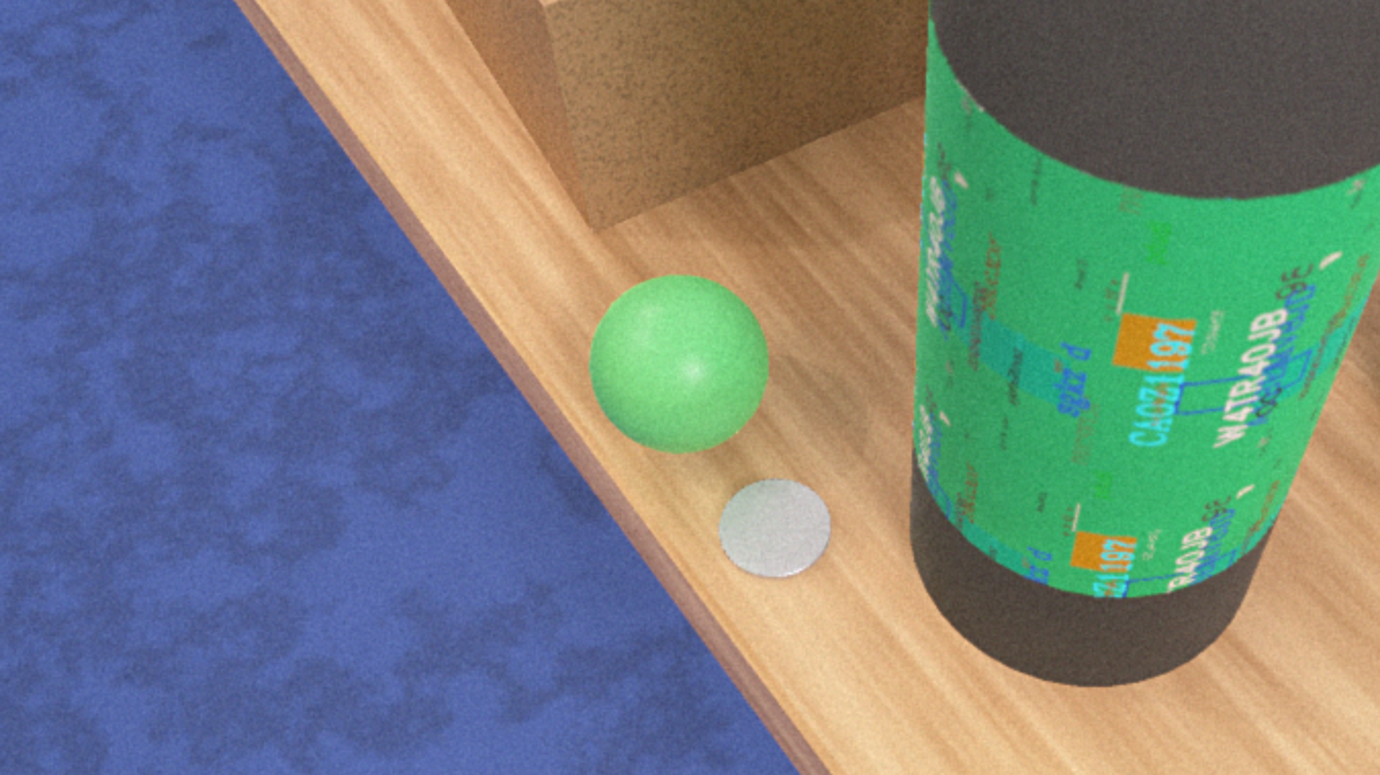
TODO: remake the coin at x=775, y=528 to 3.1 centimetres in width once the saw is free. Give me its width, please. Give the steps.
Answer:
Depth ≈ 34.6 cm
Edges: (718, 529), (831, 529)
Span in the image = 831 − 718 = 113 px
Focal length ≈ 1570 px
Physical span = depth × span in the image / focal length = 34.6 × 113 / 1570 = 2.5 cm
